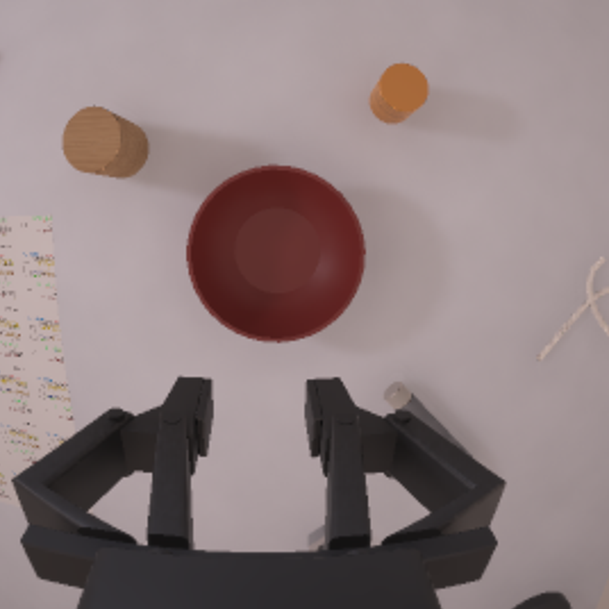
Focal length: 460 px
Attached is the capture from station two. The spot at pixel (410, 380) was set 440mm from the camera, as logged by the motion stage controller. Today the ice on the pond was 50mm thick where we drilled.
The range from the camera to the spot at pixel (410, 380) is 440mm.
